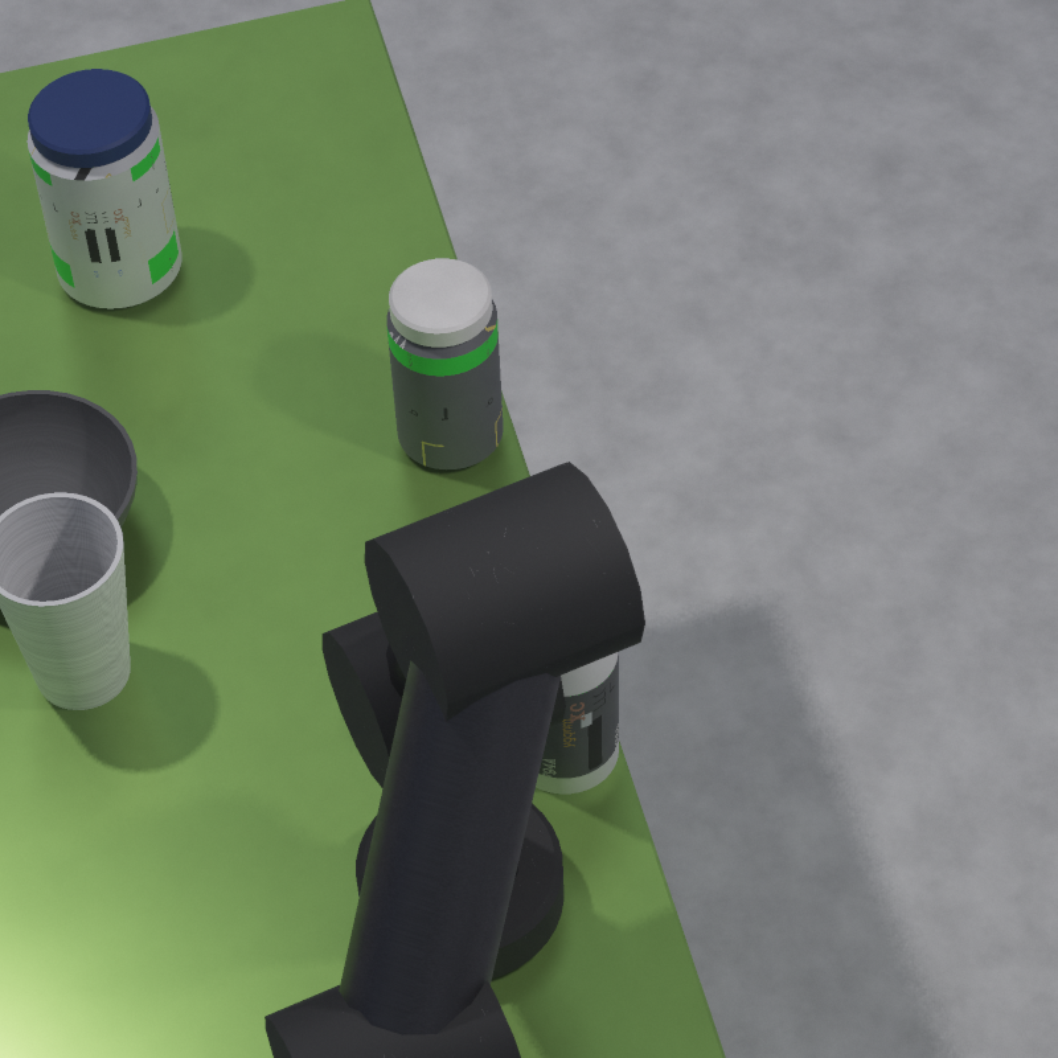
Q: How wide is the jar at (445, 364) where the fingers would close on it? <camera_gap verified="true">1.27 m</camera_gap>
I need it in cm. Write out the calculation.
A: Distance from the camera ≈ 127.0 cm (given)
Opposite edges: (391, 368), (499, 359)
Apparent size = √((499 − 391)² + (368 − 359)²) = 108 px
Focal length ≈ 2830 px
Real size = distance from the camera × apparent size ÷ focal length = 127.0 × 108 ÷ 2830 = 4.8 cm
